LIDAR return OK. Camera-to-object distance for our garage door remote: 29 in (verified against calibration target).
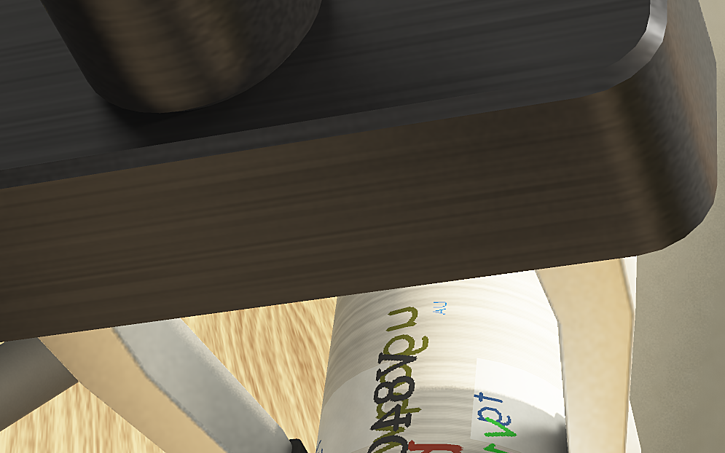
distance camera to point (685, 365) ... 107.8 in
